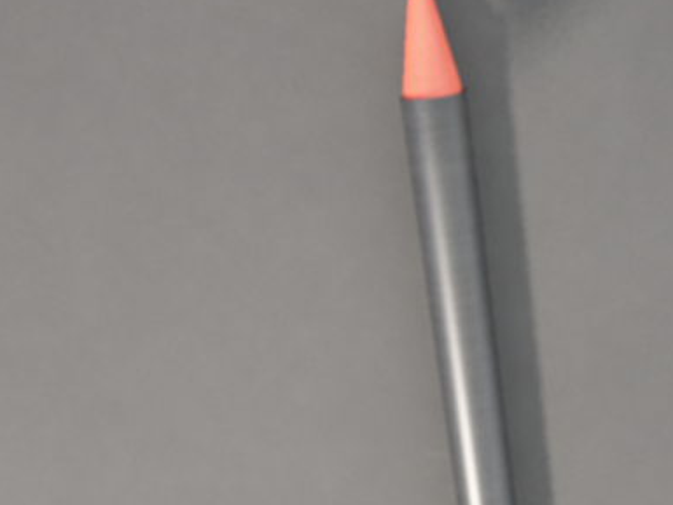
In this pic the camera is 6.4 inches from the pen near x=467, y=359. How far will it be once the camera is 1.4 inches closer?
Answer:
5 inches
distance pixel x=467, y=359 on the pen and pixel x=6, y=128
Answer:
3.4 inches
